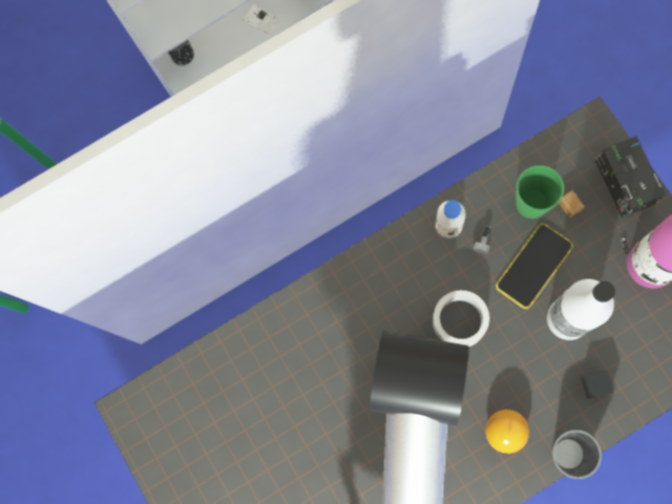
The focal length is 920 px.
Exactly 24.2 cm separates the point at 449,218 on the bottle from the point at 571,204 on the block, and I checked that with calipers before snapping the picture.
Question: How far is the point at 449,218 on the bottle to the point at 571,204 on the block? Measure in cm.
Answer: 24.2 cm

